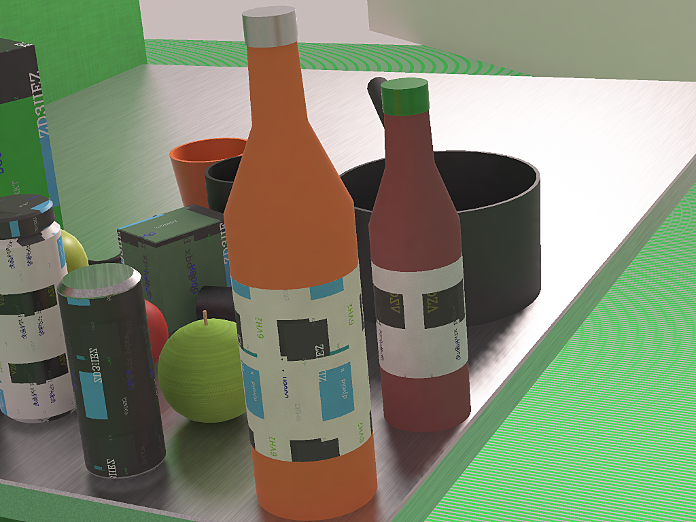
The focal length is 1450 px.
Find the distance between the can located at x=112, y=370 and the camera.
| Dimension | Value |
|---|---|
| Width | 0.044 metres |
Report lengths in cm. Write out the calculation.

Real size = 4.4 cm (your figure)
Opposite edges: (71, 378), (152, 365)
Size in pixels = sqrt((152 - 71)**2 + (378 - 365)**2) = 82 px
Depth = focal length * real size / size in pixels = 1450 * 4.4 / 82 = 77.8 cm
